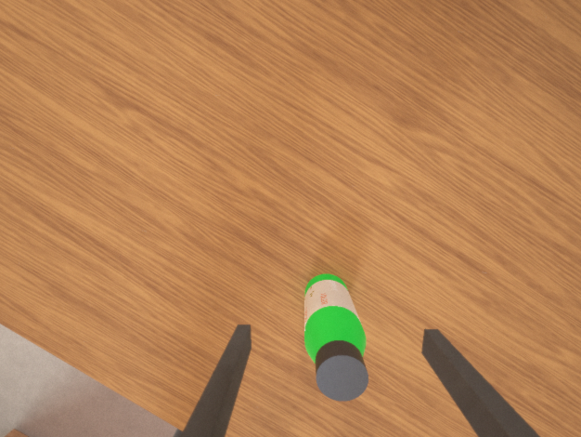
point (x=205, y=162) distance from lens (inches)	8.8
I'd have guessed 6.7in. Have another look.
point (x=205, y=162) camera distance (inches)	8.8
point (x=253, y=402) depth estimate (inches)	10.2
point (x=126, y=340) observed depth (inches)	10.1
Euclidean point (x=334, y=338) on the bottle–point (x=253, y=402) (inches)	7.3
